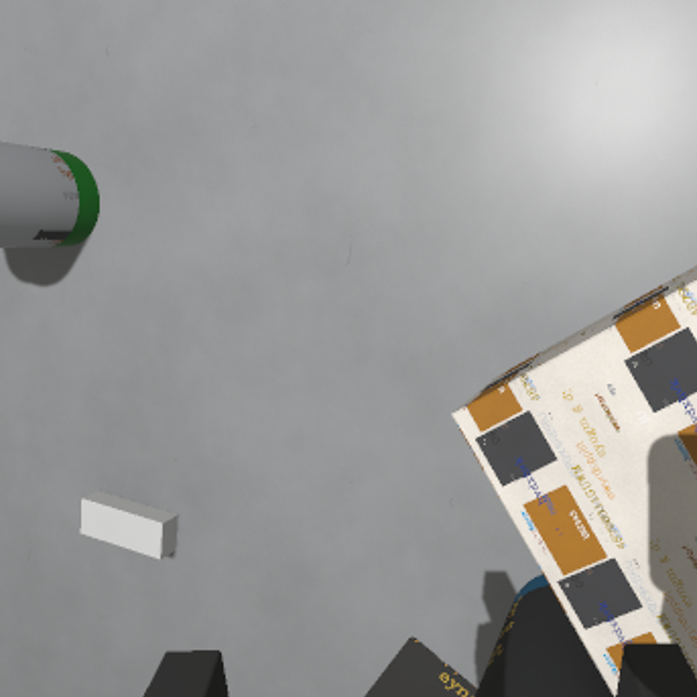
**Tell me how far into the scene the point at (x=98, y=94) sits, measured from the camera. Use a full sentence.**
In camera coordinates, the point at (x=98, y=94) has a depth of 39.9 centimeters.

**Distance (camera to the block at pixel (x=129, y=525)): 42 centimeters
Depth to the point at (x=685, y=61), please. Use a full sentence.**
The point at (x=685, y=61) is at a depth of 27.7 centimeters.

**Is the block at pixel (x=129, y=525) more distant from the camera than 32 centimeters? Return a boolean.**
True

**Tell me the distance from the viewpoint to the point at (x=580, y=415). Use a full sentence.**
The distance from the camera to the point at (x=580, y=415) is 23.6 centimeters.

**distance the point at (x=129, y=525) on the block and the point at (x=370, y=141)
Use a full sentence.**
The 3D distance between the point at (x=129, y=525) on the block and the point at (x=370, y=141) comes to 25.8 centimeters.

